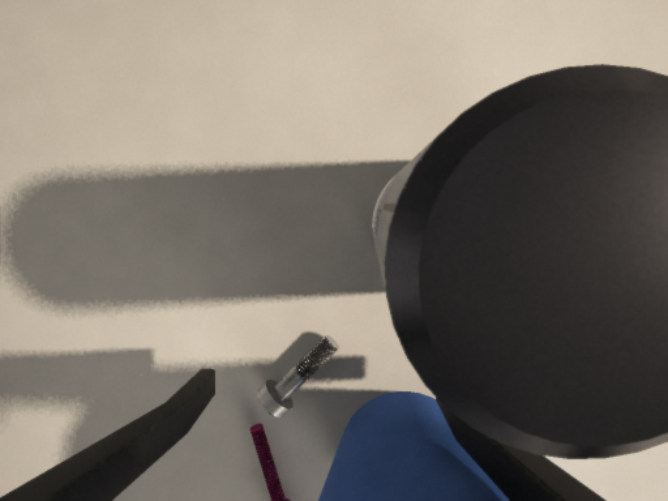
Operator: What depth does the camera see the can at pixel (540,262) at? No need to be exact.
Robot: Roughly 6 cm
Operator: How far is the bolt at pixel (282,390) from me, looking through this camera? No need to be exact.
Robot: Roughly 19 cm
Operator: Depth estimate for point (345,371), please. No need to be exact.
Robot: Roughly 20 cm
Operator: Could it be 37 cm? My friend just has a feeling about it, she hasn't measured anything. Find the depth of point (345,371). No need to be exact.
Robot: Roughly 20 cm
